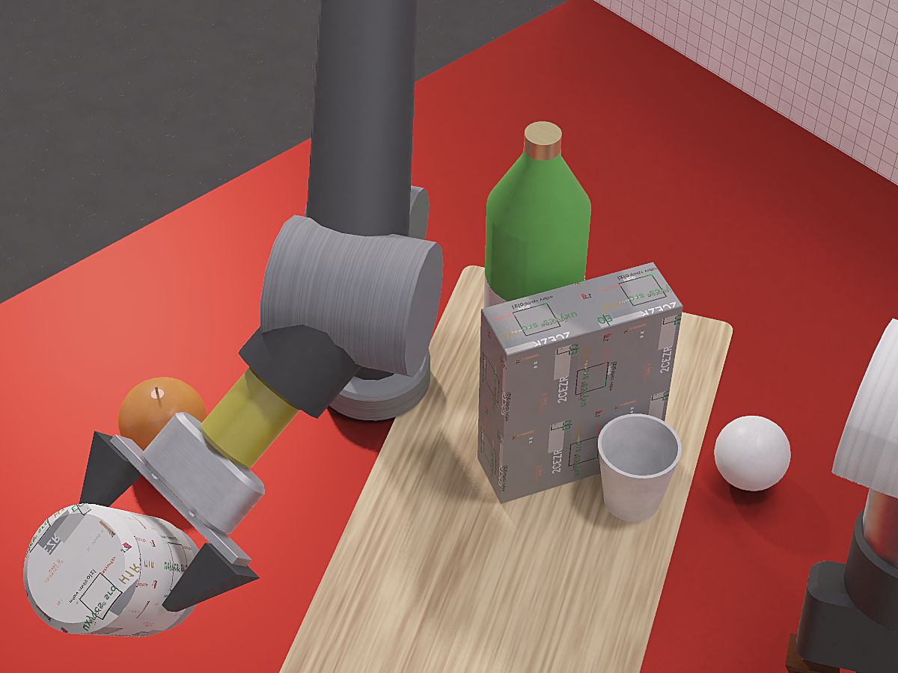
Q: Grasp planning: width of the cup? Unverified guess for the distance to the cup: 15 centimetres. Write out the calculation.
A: Depth ≈ 133.6 cm
Edges: (598, 451), (669, 481)
Span in the image = sqrt((669 - 598)^2 + (481 - 451)^2) = 77 px
Focal length ≈ 1550 px
Real span = depth * span in the image / focal length = 133.6 * 77 / 1550 = 6.6 cm
